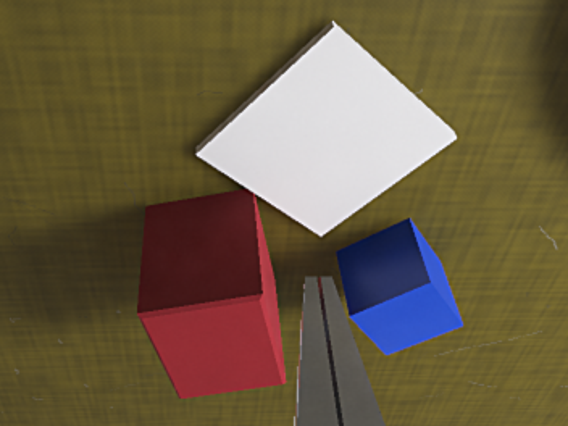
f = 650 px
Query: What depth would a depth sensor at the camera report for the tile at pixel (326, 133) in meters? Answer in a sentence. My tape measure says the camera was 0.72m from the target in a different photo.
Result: The tile at pixel (326, 133) sits 0.22m from the camera.
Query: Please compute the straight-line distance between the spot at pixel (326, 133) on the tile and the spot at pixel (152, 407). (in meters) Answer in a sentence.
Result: Taking depth into account, the spot at pixel (326, 133) on the tile and the spot at pixel (152, 407) are 0.2m apart.
